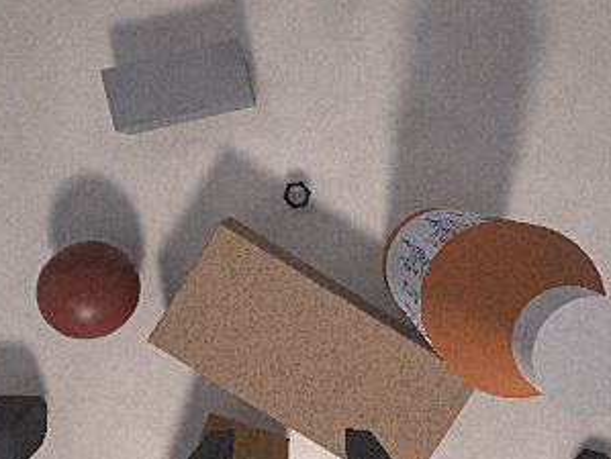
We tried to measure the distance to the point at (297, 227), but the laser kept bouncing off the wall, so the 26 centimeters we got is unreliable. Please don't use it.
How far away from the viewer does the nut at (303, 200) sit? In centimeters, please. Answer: approx. 27.9 cm
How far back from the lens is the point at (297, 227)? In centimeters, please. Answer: approx. 28.3 cm
